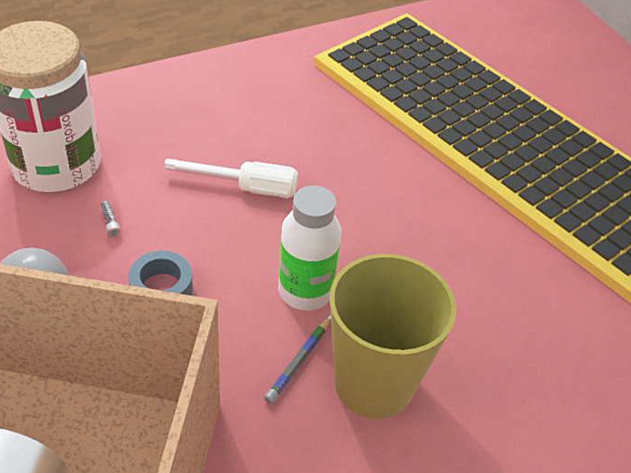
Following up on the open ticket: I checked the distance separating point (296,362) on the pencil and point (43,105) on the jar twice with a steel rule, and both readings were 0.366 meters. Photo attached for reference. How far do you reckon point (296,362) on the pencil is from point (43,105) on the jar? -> 0.366 meters
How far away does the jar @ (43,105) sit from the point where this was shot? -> 0.846 meters
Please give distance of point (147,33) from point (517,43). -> 1.925 meters
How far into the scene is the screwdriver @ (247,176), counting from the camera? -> 0.943 meters
